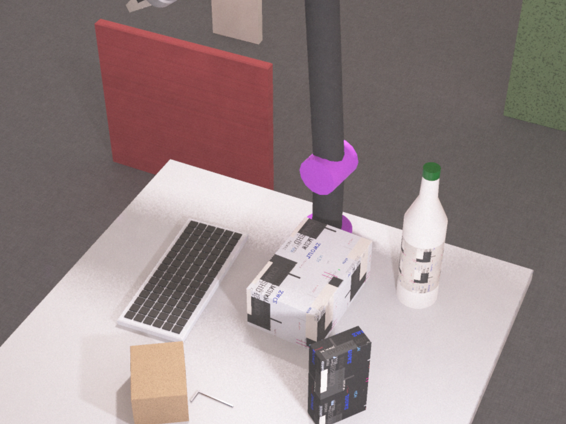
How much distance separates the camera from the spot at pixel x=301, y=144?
3.75 meters

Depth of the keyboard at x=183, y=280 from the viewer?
1.93 meters

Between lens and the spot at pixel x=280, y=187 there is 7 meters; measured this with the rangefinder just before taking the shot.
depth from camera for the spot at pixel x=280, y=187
7 meters

